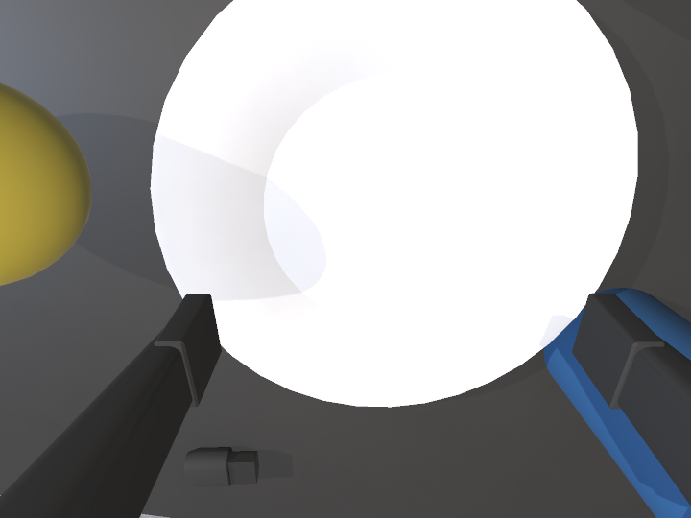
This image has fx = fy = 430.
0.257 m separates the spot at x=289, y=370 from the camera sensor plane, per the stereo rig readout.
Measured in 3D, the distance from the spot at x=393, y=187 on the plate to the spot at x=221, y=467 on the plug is 0.219 m.
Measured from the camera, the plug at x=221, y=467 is 0.289 m away.
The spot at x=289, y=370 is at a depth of 0.257 m.
